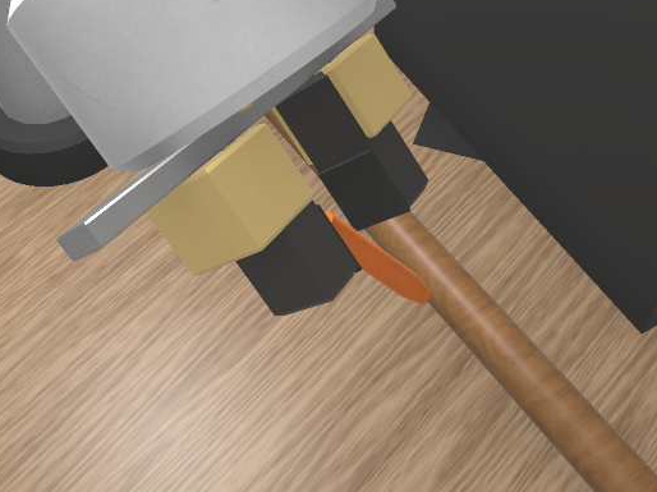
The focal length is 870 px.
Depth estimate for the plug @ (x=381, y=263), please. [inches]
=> The camera is 9 inches from the plug @ (x=381, y=263).
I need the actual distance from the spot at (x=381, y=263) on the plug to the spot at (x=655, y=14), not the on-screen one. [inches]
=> Just about 7.2 inches.
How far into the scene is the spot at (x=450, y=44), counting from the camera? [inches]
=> I'd estimate 19.1 inches.
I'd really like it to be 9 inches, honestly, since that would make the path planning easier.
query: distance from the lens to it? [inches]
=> Its depth is about 19.1 inches.
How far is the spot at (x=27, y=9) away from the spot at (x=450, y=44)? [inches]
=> I get 13.3 inches.
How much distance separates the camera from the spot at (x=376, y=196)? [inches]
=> Its depth is about 9.2 inches.
